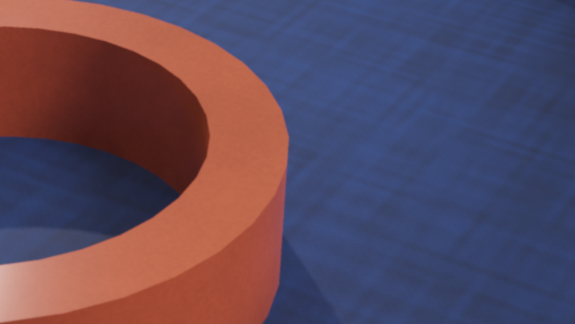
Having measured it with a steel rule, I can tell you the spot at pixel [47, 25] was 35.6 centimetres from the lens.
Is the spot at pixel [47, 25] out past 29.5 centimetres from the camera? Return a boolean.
True
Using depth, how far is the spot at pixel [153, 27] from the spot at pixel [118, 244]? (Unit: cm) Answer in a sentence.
I get 9.4 centimetres.
